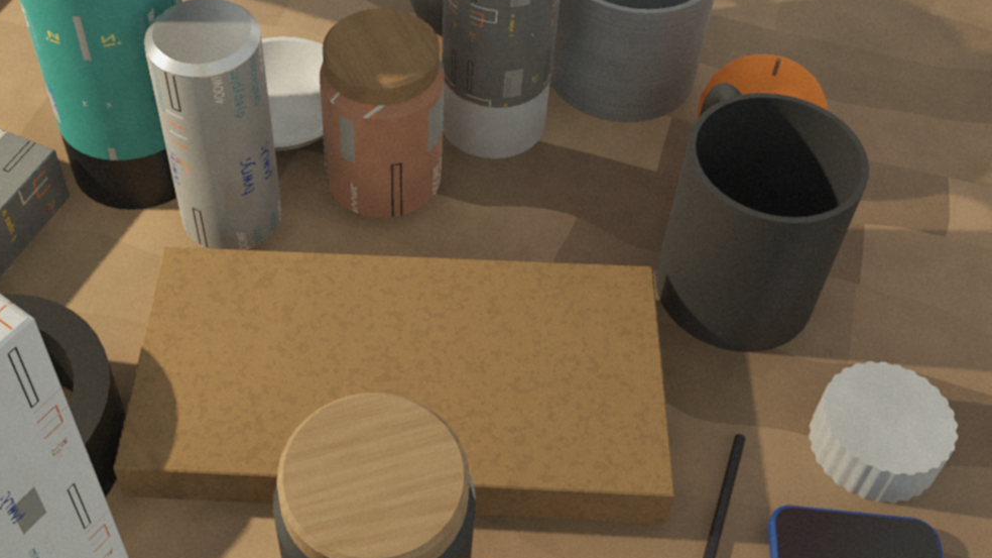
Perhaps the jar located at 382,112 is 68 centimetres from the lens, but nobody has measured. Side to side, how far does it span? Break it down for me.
Distance ≈ 61.9 cm
Endpoints: (322, 113), (442, 113)
Apparent size = 442 − 322 = 120 px
Focal length ≈ 1240 px
Actual size = distance × apparent size / focal length = 61.9 × 120 / 1240 = 6.0 cm
